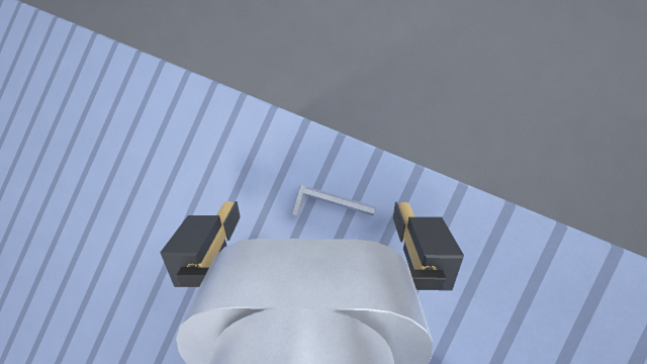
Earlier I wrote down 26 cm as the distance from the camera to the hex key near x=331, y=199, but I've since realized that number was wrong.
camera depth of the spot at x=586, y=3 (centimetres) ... 99.2
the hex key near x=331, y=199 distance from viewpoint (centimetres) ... 20.6
